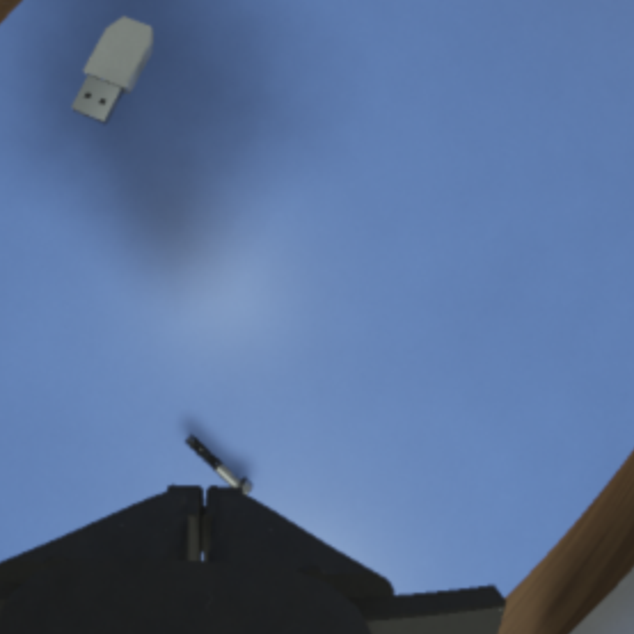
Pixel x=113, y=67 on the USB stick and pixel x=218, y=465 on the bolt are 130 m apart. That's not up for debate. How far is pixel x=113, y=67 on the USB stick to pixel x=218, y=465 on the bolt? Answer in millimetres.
It looks closer to 127mm, so I'd double-check that 130 m.
